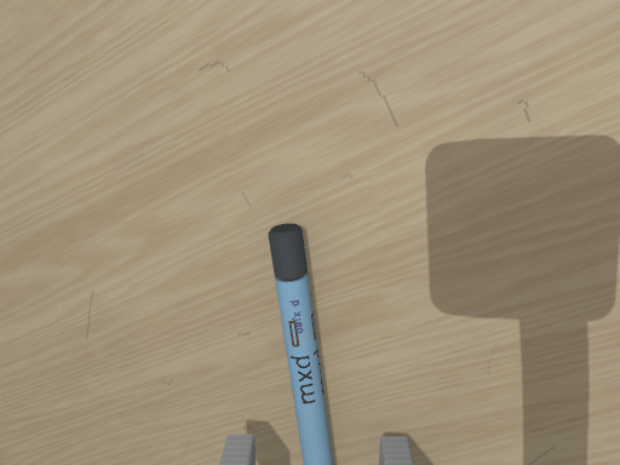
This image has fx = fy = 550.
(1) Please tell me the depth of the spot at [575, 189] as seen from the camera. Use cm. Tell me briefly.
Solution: Estimated at 14 centimeters.
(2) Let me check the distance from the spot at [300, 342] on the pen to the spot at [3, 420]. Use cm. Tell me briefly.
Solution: Roughly 14.4 centimeters in a straight line.
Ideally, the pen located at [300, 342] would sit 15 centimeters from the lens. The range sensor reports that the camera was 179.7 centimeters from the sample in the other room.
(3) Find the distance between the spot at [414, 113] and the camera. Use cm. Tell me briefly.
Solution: Approximately 14.3 centimeters.
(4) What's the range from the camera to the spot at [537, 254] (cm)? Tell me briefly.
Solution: Looks like 14.8 centimeters.
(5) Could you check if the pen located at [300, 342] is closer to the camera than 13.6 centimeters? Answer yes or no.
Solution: No
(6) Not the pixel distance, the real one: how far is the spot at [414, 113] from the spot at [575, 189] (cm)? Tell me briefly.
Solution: Estimated: 4.6 centimeters.
